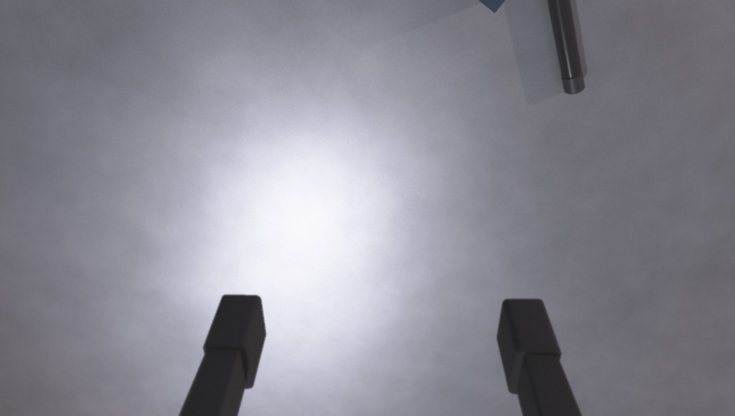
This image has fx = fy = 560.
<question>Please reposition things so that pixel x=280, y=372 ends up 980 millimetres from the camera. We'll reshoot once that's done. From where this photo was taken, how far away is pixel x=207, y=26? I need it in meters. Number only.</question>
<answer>0.297</answer>
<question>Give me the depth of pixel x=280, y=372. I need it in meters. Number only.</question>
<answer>0.434</answer>
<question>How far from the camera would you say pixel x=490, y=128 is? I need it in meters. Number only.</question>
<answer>0.324</answer>
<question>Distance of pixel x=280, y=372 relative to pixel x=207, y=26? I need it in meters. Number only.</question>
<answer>0.264</answer>
